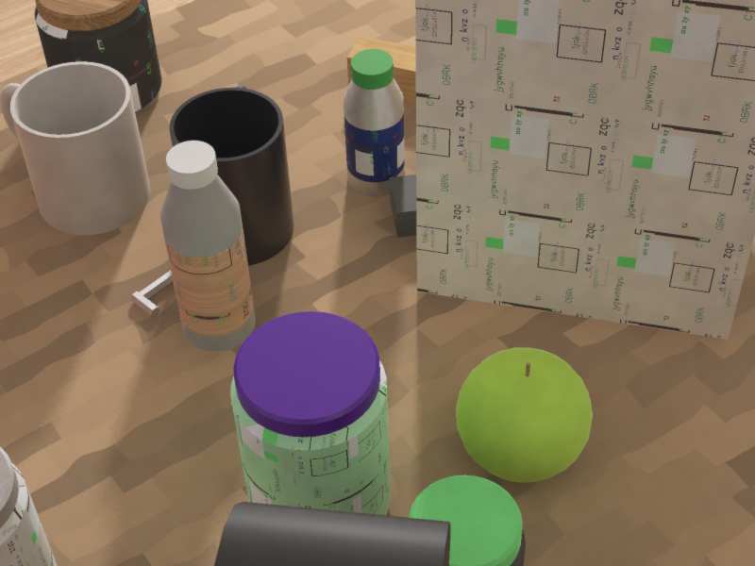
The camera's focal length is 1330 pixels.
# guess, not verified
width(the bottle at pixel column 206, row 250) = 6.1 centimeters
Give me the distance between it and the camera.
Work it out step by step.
Real size ≈ 5.0 cm
Edge pixels: (167, 253), (244, 238)
Size in the image = √((244 − 167)² + (253 − 238)²) = 78 px
Distance = focal length × real size / size in the image = 1330 × 5.0 / 78 = 85.3 cm
